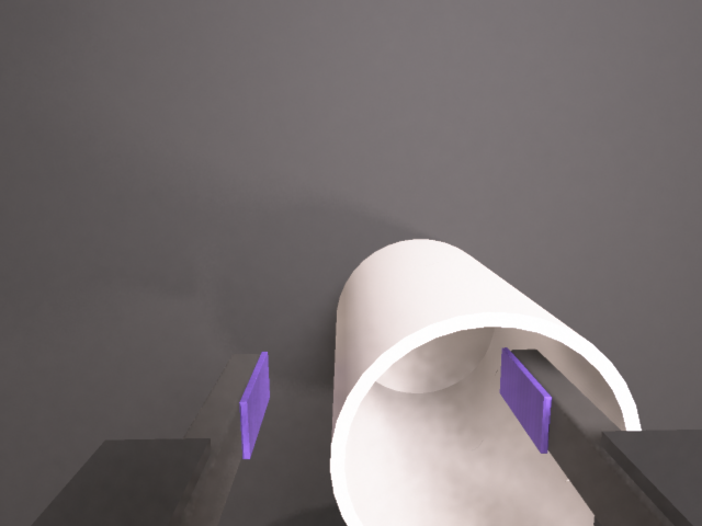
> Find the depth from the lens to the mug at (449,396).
8.1 inches
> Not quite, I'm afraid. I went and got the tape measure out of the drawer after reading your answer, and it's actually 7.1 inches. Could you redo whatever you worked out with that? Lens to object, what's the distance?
7.1 inches
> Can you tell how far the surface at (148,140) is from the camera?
6.7 inches
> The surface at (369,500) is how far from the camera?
4.4 inches
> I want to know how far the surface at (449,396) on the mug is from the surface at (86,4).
7 inches
